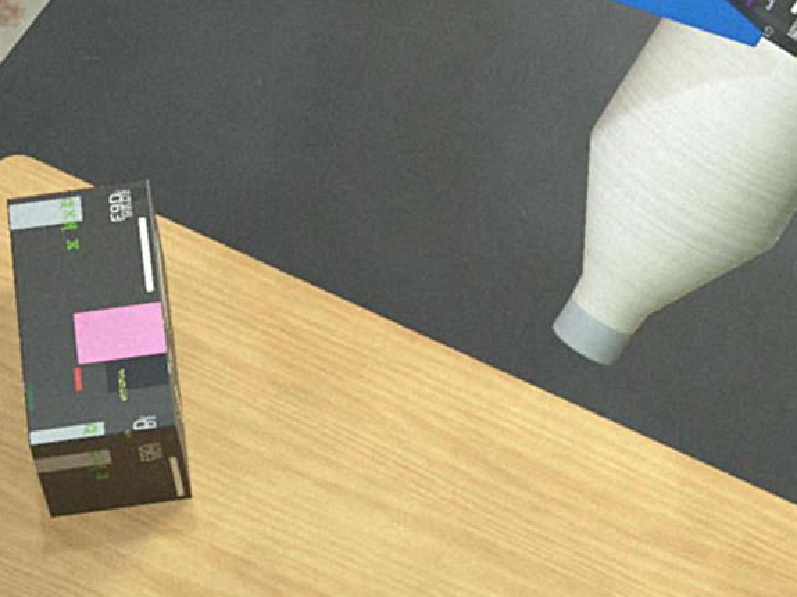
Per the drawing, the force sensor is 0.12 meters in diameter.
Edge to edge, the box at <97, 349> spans 0.07 meters.
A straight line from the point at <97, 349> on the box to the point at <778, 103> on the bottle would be 0.38 meters long.
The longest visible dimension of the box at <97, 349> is 0.15 meters.
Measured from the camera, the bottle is 1.36 meters away.
